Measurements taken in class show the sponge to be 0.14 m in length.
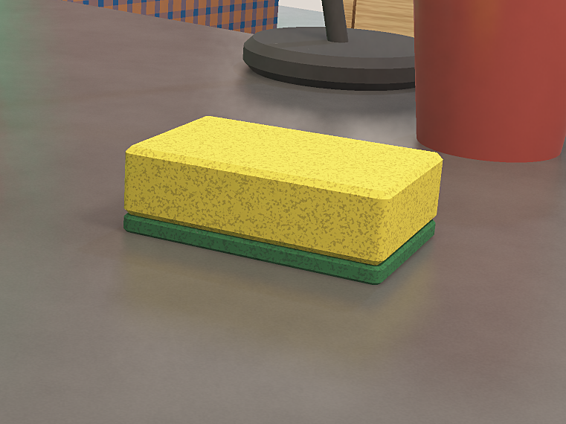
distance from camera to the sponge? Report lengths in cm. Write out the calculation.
Physical span ≈ 14.0 cm (as stated)
Edge pixels: (125, 173), (435, 223)
Span in pixels = √((435 - 125)² + (223 - 173)²) = 314 px
Focal length ≈ 1170 px
Depth = focal length · physical span / span in pixels = 1170 · 14.0 / 314 = 52.2 cm
